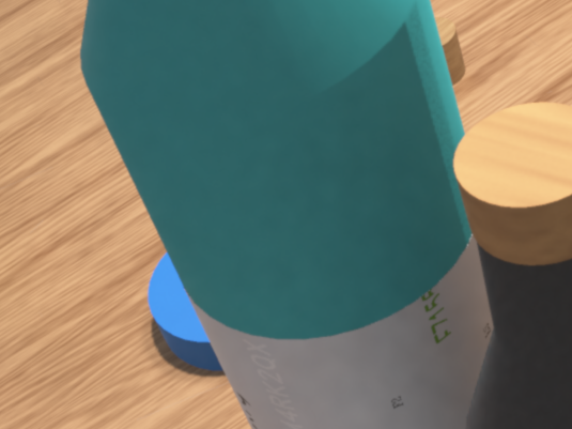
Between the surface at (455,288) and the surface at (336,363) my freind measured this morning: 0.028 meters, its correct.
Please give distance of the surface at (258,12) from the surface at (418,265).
0.066 meters
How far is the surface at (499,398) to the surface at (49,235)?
0.282 meters
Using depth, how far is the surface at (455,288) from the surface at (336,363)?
0.028 meters
